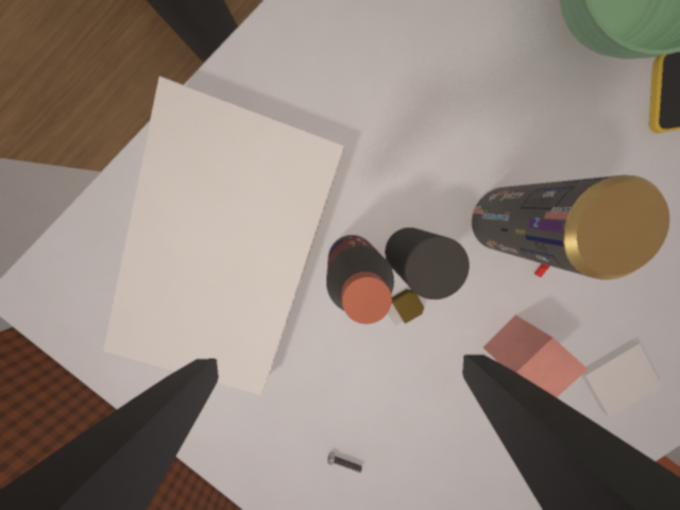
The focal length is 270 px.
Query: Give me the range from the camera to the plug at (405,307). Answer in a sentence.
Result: Seen from the camera, the plug at (405,307) lies at a depth of 28.5 cm.
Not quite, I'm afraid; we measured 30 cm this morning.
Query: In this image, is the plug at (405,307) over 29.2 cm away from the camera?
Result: Yes
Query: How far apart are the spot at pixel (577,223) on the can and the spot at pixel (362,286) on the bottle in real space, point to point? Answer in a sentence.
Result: The Euclidean distance from the spot at pixel (577,223) on the can to the spot at pixel (362,286) on the bottle measures 14.4 cm.
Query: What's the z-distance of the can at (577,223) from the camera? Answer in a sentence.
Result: The range from the camera to the can at (577,223) is 17.1 cm.
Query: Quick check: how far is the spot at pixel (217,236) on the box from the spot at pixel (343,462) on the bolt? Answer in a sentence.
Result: From the spot at pixel (217,236) on the box to the spot at pixel (343,462) on the bolt it is 32.3 cm.
